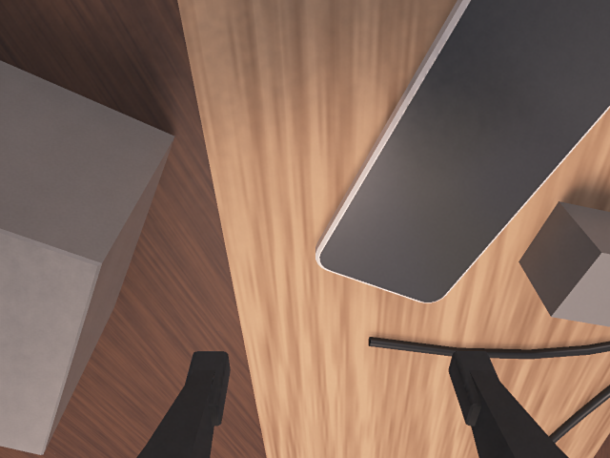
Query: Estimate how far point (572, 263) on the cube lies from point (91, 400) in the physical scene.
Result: ~0.305 m
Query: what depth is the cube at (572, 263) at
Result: ~0.194 m
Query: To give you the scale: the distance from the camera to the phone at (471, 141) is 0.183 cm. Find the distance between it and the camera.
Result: It looks closer to 0.183 m, so I'd double-check that 0.183 cm.
